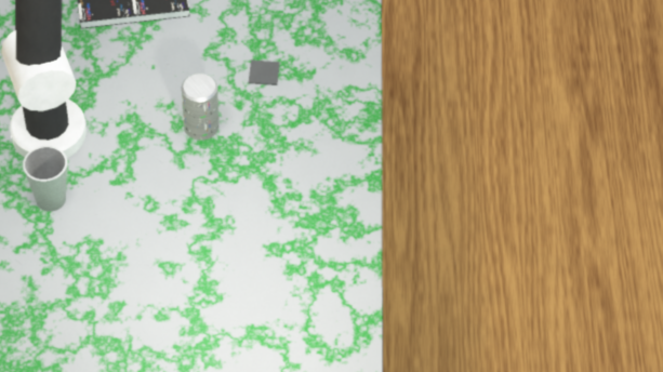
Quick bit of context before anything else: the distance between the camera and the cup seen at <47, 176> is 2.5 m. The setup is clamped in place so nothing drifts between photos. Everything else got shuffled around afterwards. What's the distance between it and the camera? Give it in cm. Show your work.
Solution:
Depth: about 250.0 cm (as stated)
So the depth is 250.0 cm.
